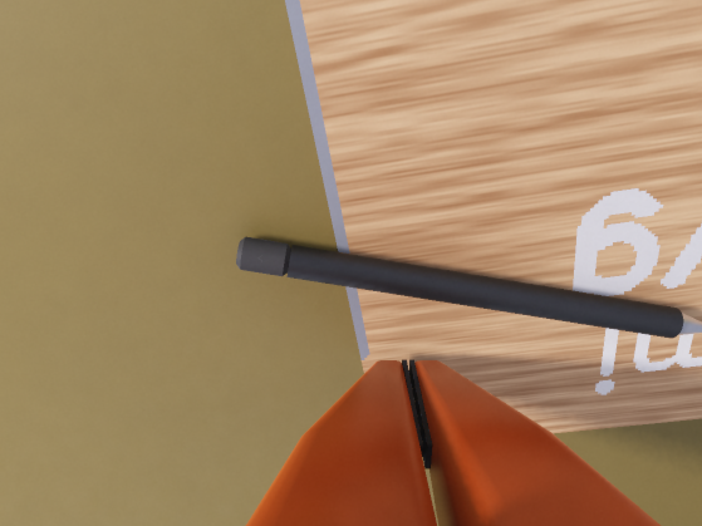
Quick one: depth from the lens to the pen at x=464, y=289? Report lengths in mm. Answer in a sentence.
It's about 115 mm away.
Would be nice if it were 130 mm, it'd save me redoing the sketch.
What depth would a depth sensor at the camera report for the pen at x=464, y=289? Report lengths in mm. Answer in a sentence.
It's 115 mm away.
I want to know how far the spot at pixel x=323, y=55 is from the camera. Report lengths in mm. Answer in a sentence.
The depth is 96 mm.
